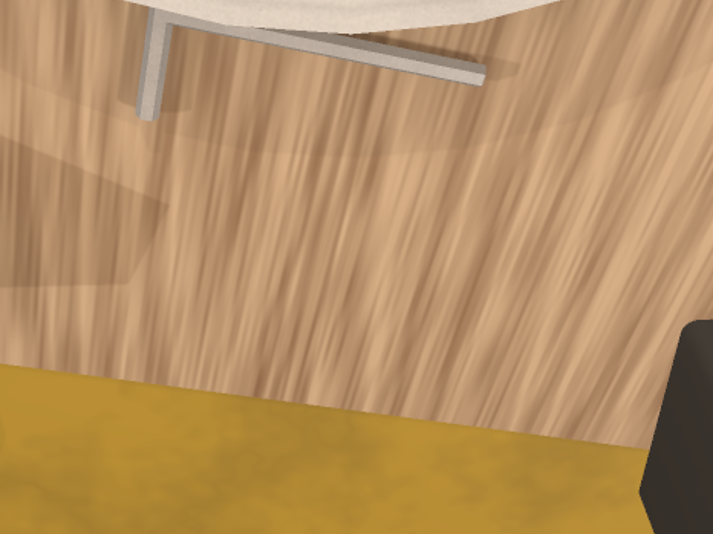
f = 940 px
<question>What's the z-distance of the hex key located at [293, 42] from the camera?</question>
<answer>179 millimeters</answer>
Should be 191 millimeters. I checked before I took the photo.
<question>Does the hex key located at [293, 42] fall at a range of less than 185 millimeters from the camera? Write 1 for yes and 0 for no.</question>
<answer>0</answer>
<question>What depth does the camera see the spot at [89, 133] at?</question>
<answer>205 millimeters</answer>
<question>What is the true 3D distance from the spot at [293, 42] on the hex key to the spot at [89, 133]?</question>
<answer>51 millimeters</answer>
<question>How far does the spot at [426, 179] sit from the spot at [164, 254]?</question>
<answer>65 millimeters</answer>
